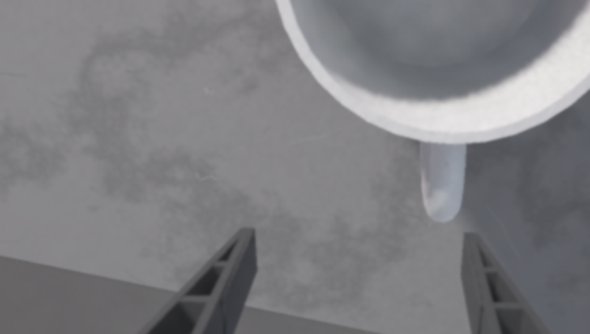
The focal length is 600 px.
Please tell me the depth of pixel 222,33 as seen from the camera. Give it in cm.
22.9 centimetres
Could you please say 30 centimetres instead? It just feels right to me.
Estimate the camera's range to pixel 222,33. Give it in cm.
22.9 centimetres
